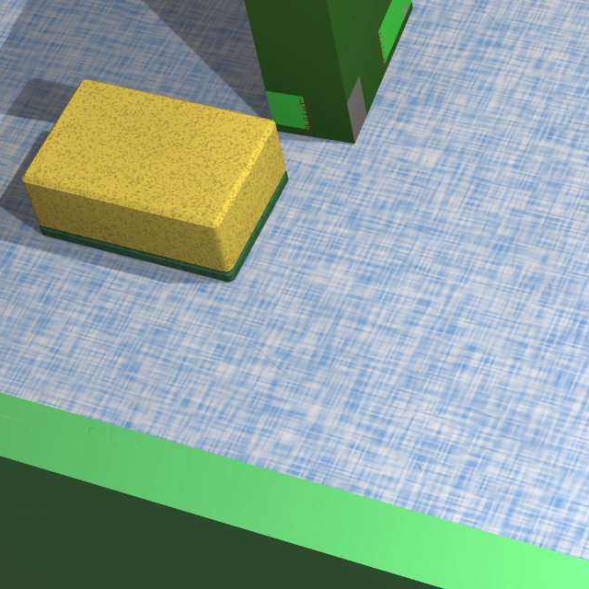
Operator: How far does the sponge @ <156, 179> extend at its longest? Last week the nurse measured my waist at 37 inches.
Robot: roughly 4.1 inches
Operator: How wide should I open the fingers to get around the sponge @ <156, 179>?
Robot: roughly 2.8 inches
